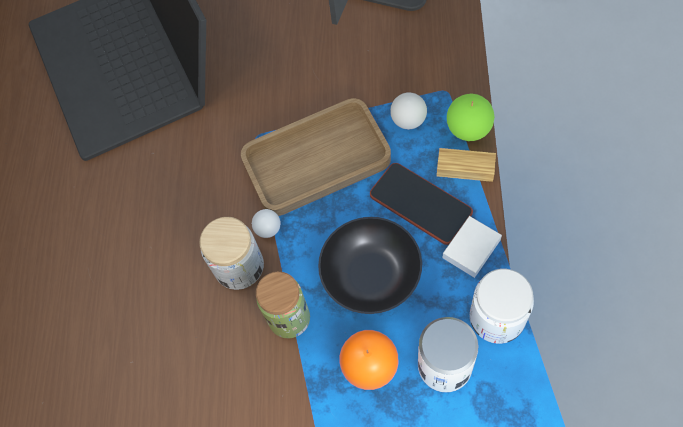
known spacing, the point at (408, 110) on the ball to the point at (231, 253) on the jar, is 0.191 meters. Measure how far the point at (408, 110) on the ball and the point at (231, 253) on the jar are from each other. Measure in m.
0.191 meters

